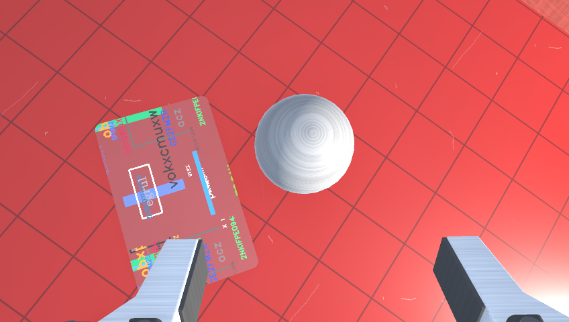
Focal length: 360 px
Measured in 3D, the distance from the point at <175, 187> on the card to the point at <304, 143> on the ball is 69 mm.
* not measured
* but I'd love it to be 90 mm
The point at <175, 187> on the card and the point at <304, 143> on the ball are 69 mm apart.
